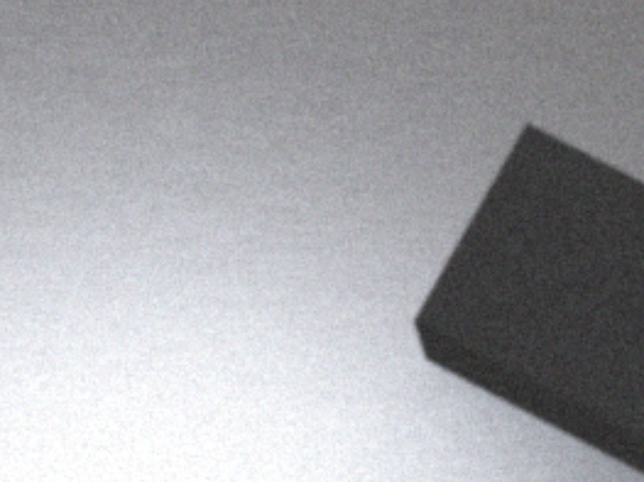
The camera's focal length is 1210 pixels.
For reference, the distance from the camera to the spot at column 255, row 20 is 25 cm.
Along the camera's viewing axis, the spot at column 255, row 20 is 25 cm out.
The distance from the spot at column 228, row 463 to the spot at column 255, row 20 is 8.7 cm.
